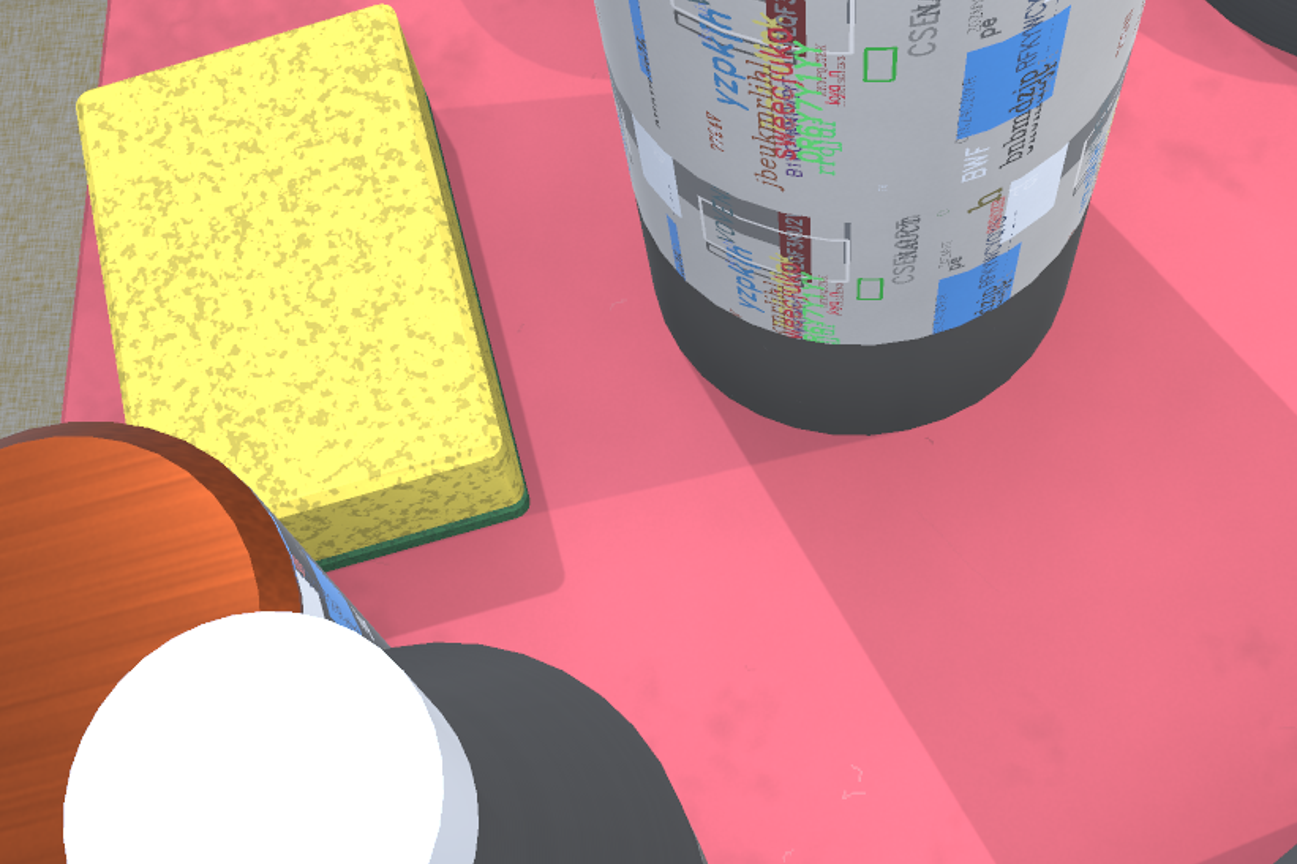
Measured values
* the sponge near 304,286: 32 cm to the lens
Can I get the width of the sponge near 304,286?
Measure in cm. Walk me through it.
Distance ~ 32.0 cm (your figure)
Edge pixels: (113, 348), (469, 258)
Size in pixels = sqrt((469 - 113)**2 + (348 - 258)**2) = 367 px
Focal length ~ 1630 px
Physical size = distance * size in pixels / focal length = 32.0 * 367 / 1630 = 7.2 cm
